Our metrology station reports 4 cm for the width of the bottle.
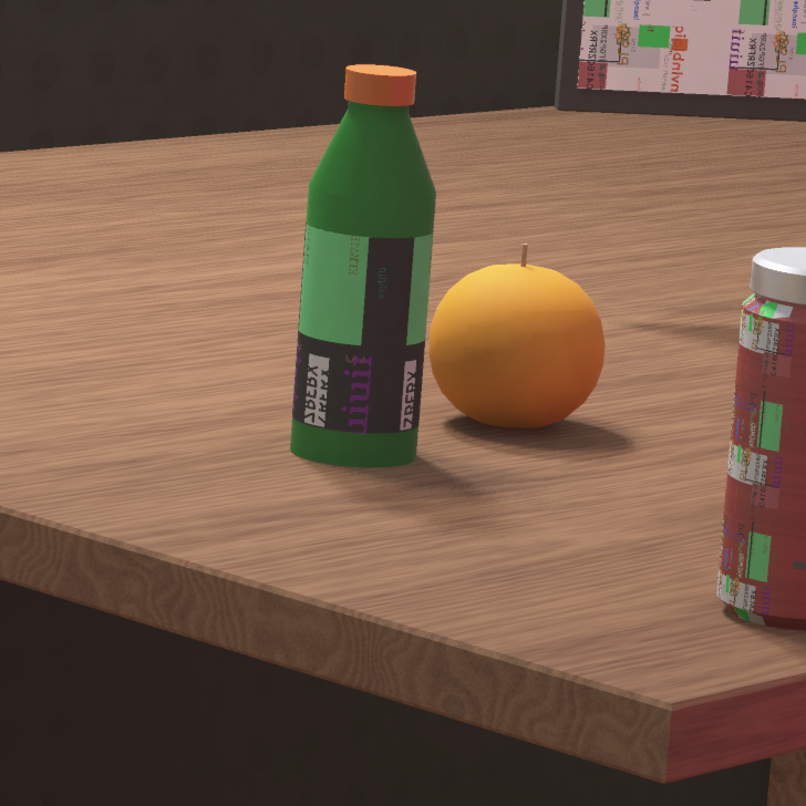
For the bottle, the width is 4 cm.
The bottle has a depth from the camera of 159 cm.
